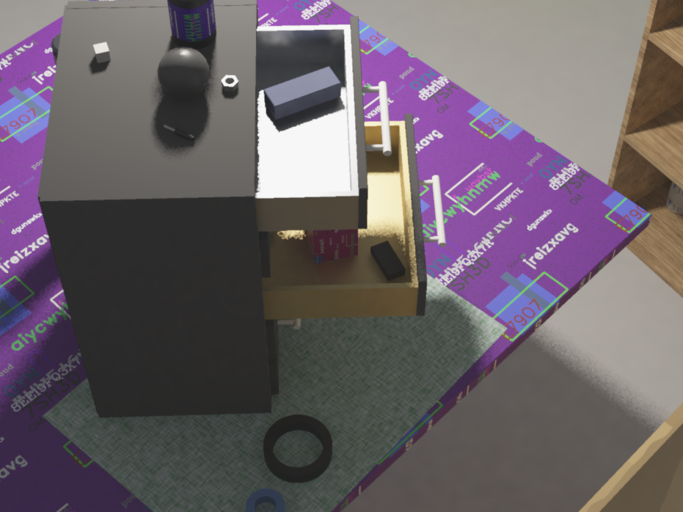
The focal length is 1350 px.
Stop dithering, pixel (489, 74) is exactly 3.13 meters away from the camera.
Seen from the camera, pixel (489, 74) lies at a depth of 3.13 meters.
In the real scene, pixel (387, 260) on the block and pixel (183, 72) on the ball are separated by 0.37 meters, point to point.
